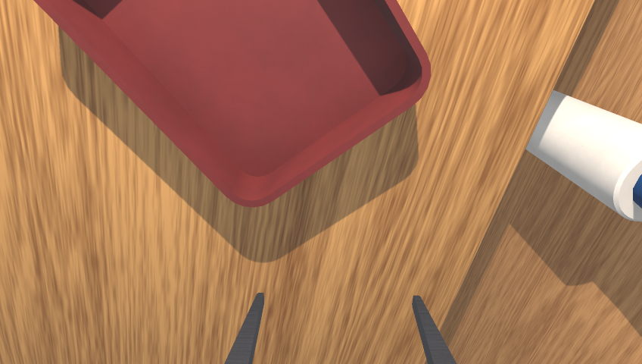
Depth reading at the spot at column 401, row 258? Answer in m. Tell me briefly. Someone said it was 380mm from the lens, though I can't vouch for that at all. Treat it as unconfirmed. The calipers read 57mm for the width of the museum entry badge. About 0.426 metres.
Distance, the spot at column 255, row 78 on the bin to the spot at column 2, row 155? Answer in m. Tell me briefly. Somewhere around 0.249 metres.
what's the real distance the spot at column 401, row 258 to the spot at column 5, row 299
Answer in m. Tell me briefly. Close to 0.45 metres.
